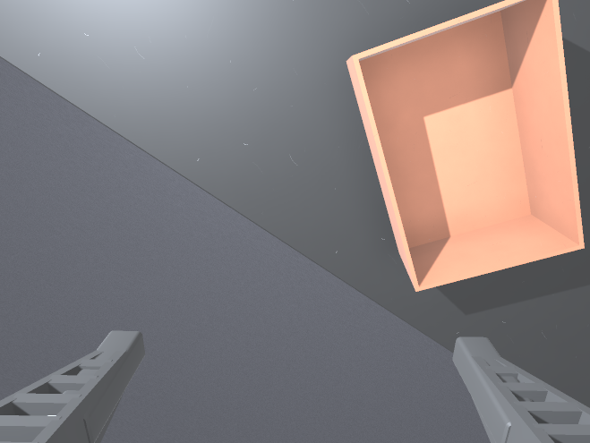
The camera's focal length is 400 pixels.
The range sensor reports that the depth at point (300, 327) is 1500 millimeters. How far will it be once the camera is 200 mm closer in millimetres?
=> It works out to 1300 mm.
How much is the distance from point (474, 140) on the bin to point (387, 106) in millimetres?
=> 96 mm
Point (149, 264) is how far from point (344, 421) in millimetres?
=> I get 1022 mm.
